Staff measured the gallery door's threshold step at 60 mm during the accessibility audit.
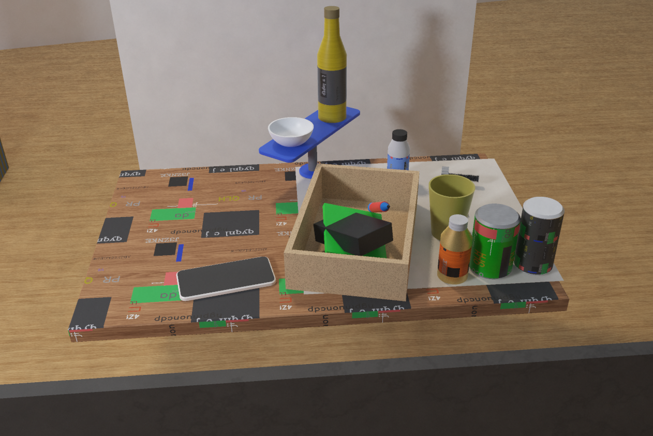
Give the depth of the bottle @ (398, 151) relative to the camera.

1388 mm or so.

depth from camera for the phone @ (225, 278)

I'd estimate 1171 mm.

